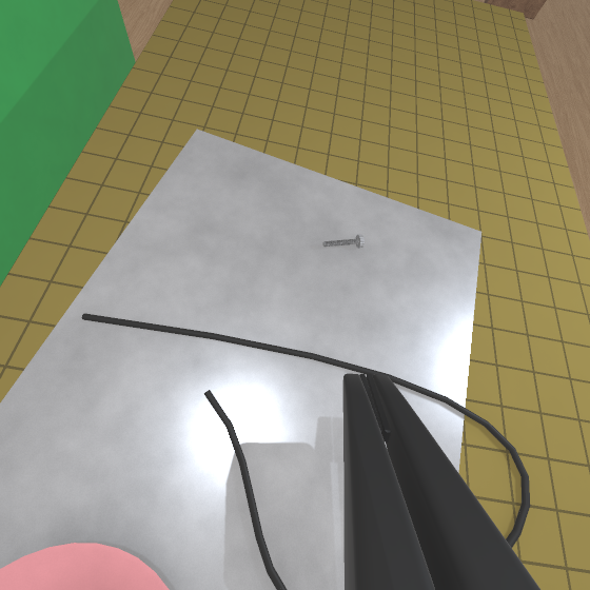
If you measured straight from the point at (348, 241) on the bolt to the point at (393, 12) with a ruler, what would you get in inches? around 20.3 in
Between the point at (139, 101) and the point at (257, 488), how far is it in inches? around 17.7 in
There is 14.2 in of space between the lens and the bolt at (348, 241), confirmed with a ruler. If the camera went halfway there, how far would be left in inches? 7.1 in
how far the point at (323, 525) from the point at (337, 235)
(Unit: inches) around 10.9 in
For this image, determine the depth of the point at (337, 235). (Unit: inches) around 14.7 in
